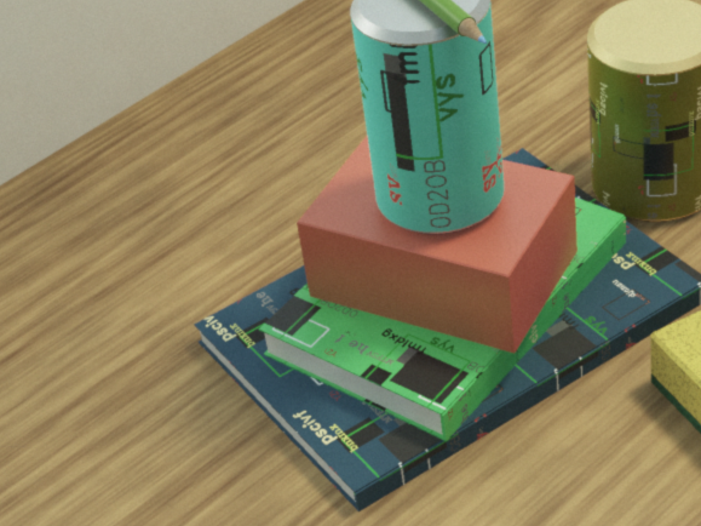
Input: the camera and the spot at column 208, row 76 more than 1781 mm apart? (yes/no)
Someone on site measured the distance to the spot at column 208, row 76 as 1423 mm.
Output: No
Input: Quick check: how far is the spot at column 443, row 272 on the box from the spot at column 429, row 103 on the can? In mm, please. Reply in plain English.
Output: Measured in 3D, the distance from the spot at column 443, row 272 on the box to the spot at column 429, row 103 on the can is 118 mm.
